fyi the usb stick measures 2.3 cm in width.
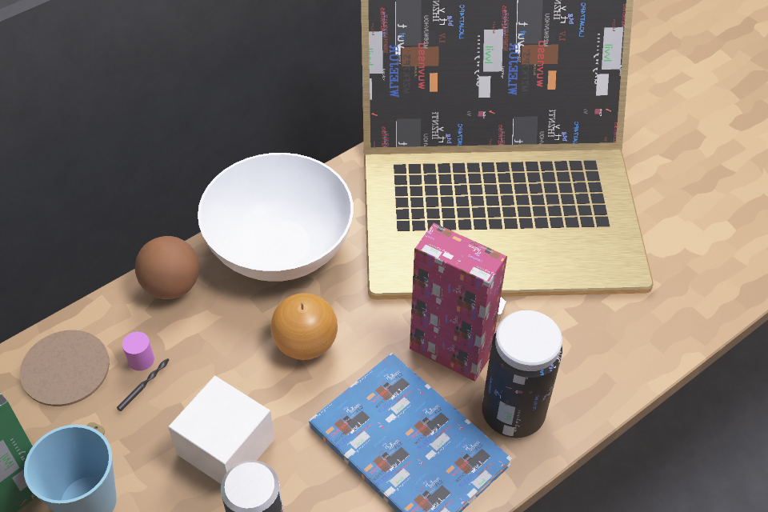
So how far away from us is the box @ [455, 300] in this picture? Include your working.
Real size ≈ 9.2 cm
Edge pixels: (412, 295), (498, 309)
Apparent size = √((498 − 412)² + (309 − 295)²) = 87 px
Focal length ≈ 1040 px
Distance = focal length × real size ÷ apparent size = 1040 × 9.2 ÷ 87 = 110.0 cm
